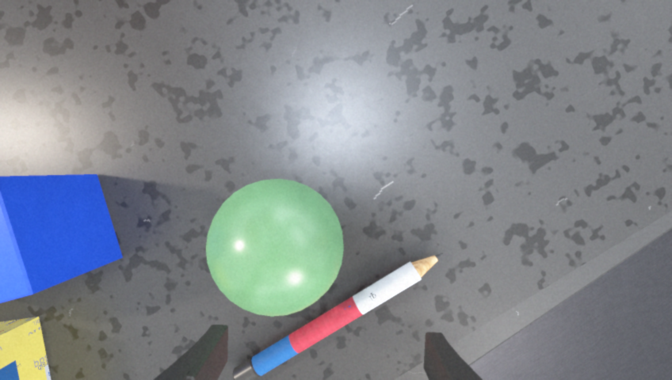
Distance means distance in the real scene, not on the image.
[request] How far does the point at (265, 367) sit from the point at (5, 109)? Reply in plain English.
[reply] Straight line: 18 centimetres.
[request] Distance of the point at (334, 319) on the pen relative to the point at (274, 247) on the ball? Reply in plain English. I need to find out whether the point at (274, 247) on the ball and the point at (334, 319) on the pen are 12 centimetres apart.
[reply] 6.7 centimetres or so.
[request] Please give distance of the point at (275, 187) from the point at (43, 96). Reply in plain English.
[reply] 13.4 centimetres
